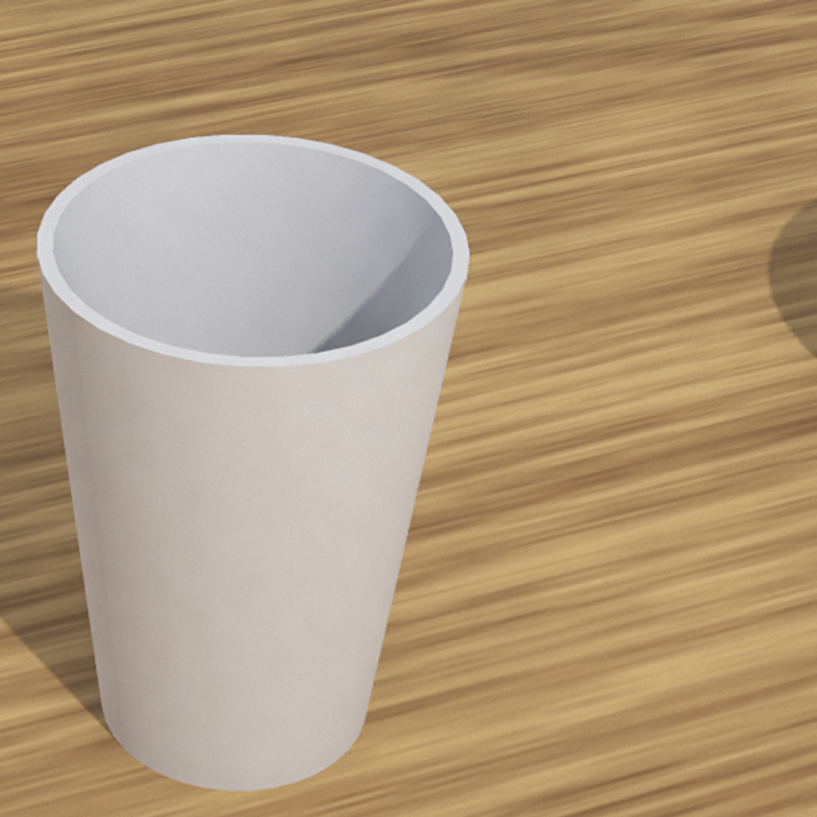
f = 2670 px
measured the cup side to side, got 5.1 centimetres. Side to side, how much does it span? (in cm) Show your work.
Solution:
True size = 5.1 cm (given)
No estimate is needed, so the answer is 5.1 cm.
